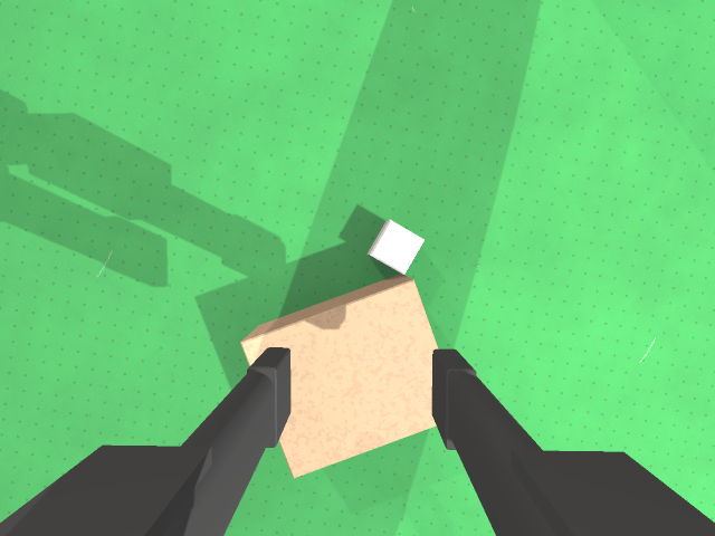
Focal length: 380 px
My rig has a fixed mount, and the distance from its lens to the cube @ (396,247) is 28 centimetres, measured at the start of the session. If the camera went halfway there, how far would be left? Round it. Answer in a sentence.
That would be 14 centimetres.
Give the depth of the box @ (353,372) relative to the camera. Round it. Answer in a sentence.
The camera is 26 centimetres from the box @ (353,372).
